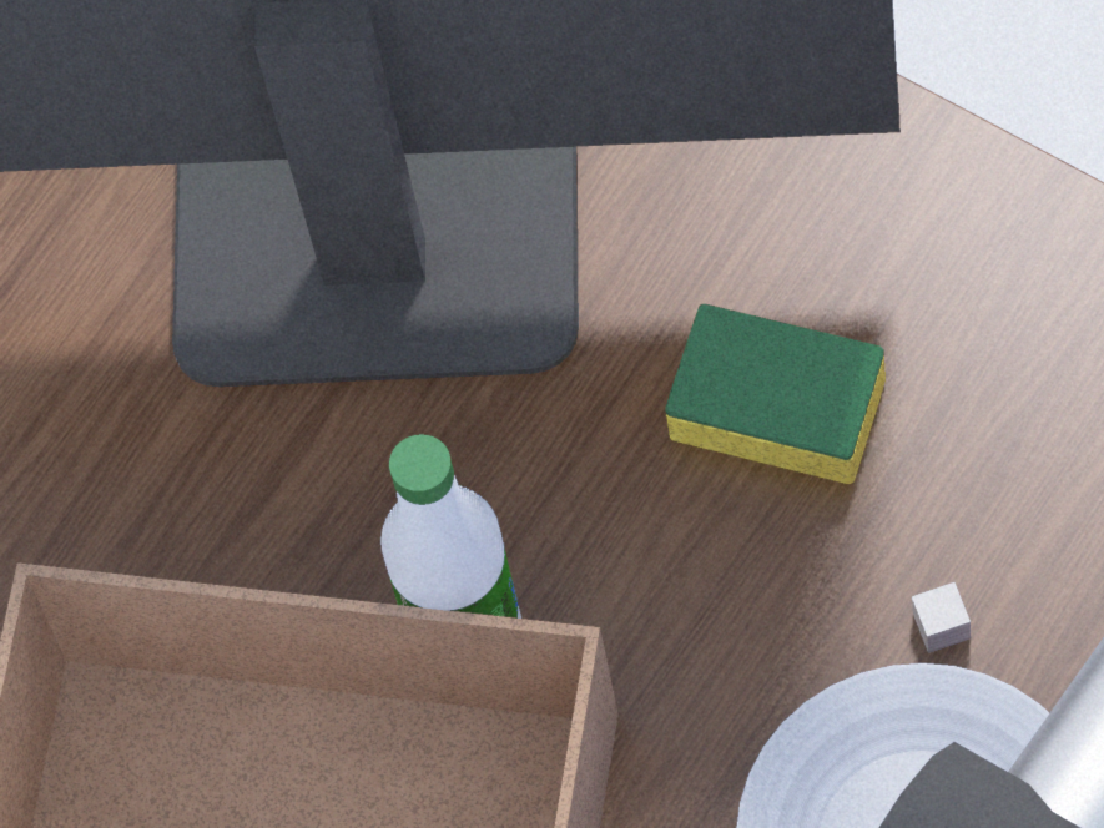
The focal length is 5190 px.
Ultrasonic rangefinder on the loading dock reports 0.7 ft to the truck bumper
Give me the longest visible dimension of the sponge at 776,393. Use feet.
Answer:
0.4 ft
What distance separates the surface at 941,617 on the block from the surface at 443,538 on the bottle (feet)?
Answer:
0.9 ft
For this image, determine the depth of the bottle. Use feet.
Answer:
8.4 ft
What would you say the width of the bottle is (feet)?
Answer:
0.2 ft
